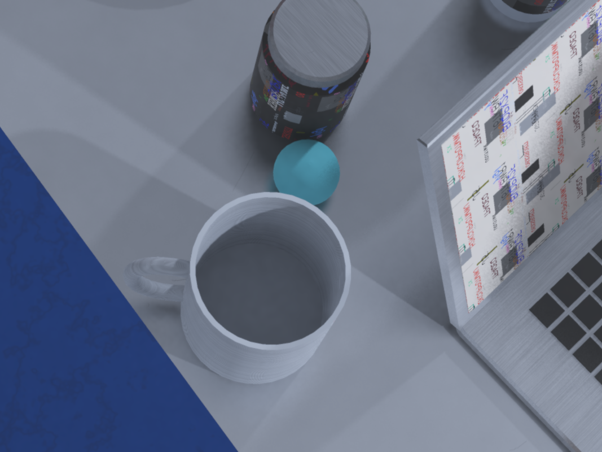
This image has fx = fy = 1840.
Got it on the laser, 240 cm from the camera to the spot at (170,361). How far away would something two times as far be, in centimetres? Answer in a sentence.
It works out to 480 cm.
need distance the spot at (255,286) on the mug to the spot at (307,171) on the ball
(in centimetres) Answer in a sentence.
A string stretched from the spot at (255,286) on the mug to the spot at (307,171) on the ball would measure 9.5 cm.
